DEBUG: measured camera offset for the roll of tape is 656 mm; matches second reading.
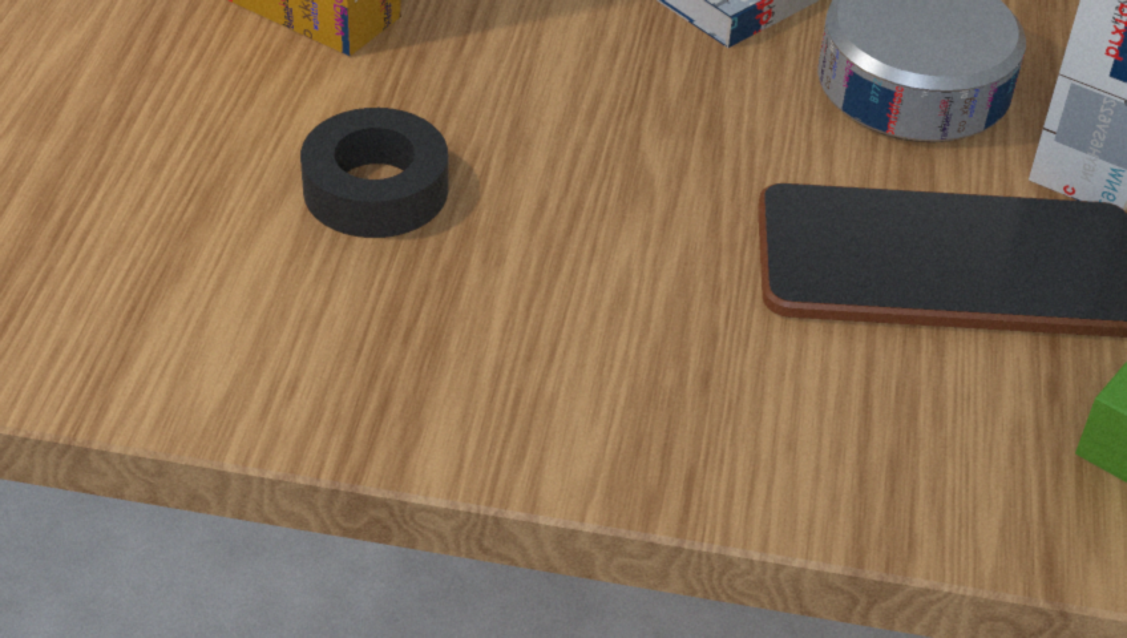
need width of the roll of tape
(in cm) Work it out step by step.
Distance ~ 65.6 cm (from the question)
Opposite edges: (302, 172), (447, 172)
Size in pixels = 447 - 302 = 145 px
Focal length ~ 1830 px
Actual size = distance * size in pixels / focal length = 65.6 * 145 / 1830 = 5.2 cm
